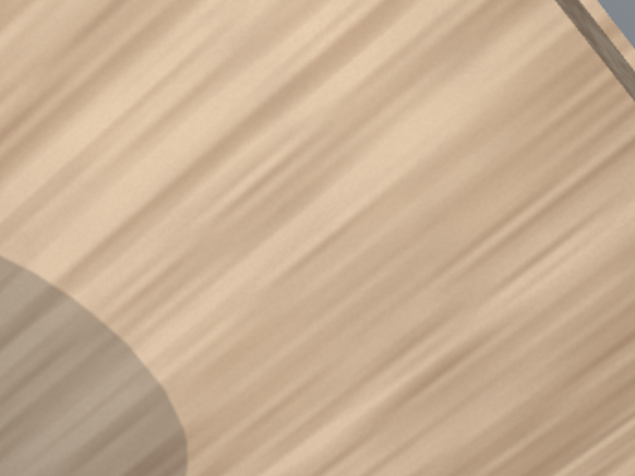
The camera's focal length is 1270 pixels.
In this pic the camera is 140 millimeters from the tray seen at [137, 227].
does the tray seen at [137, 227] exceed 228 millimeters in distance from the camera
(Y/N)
N
